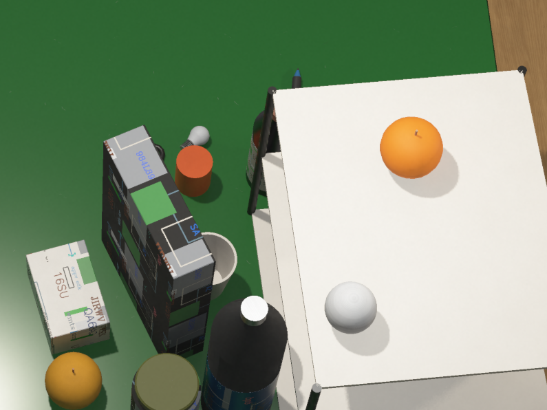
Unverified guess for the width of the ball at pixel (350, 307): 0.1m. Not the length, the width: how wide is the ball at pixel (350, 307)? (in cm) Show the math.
Distance ≈ 224.2 cm
Endpoints: (325, 307), (376, 307)
Apparent size = 376 - 325 = 51 px
Focal length ≈ 2090 px
Real size = distance × apparent size / focal length = 224.2 × 51 / 2090 = 5.5 cm
